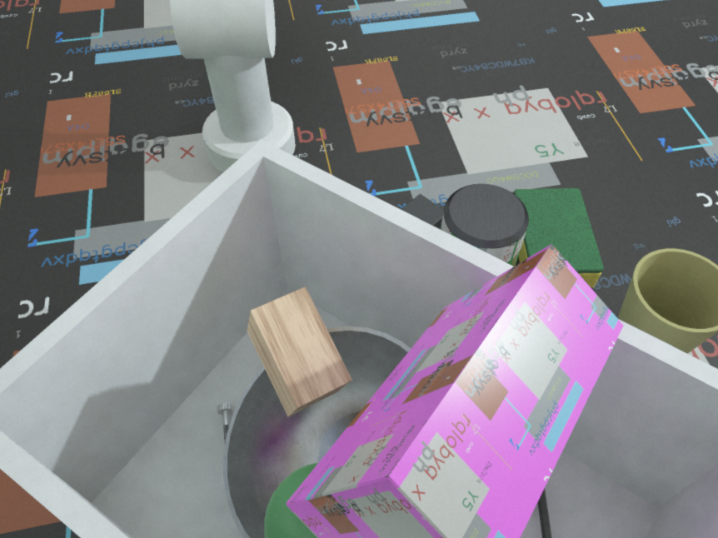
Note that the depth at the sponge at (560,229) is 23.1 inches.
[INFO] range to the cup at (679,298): 20.7 inches
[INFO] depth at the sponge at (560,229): 23.1 inches
